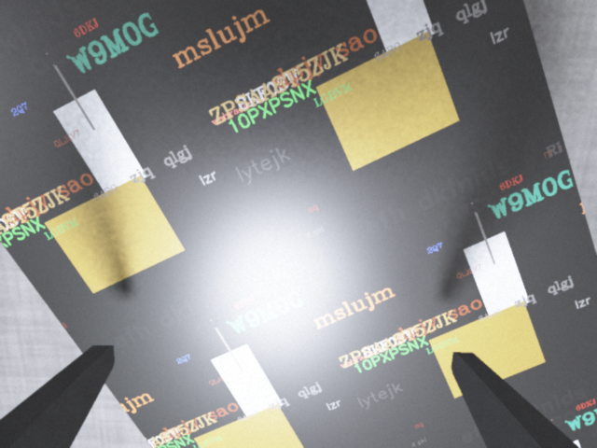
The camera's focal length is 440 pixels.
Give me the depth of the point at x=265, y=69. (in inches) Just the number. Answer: 4.5
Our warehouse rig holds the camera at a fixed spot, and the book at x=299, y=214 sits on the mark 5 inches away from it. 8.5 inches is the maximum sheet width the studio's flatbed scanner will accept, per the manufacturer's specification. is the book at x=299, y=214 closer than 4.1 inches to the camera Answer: Nope
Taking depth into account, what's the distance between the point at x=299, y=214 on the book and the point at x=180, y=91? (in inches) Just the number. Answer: 1.8
